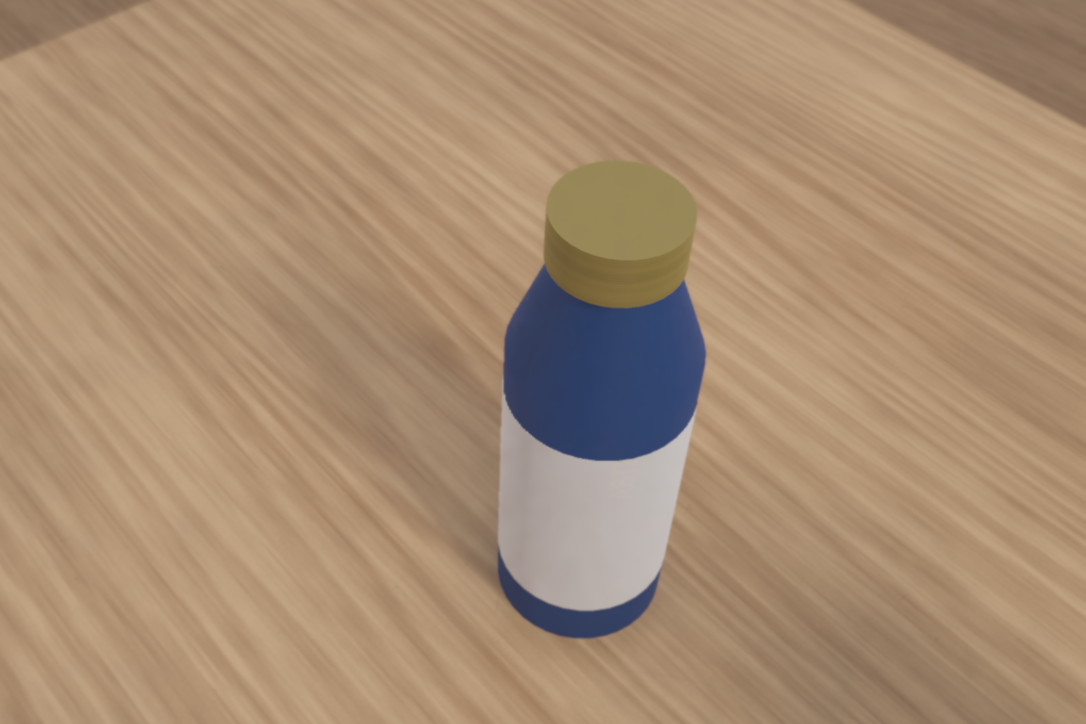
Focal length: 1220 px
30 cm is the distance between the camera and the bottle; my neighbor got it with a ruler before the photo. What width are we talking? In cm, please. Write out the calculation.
Distance from the camera = 30.0 cm, as given
Edge pixels: (503, 395), (697, 403)
Size in pixels = √((697 - 503)² + (403 - 395)²) = 194 px
Physical size = distance from the camera · size in pixels / focal length = 30.0 · 194 / 1220 = 4.8 cm
